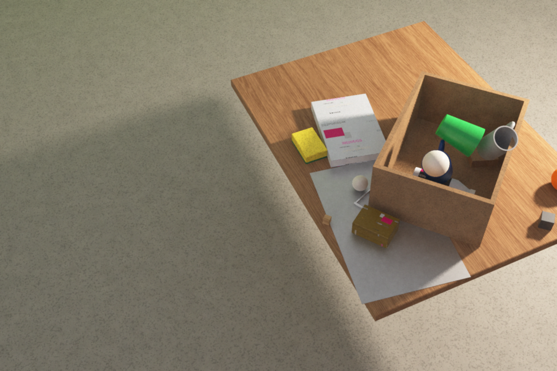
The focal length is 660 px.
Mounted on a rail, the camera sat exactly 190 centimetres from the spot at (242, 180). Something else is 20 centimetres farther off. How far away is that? 210 centimetres
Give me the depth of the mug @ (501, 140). 124 centimetres
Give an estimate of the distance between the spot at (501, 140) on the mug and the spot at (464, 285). 53 centimetres
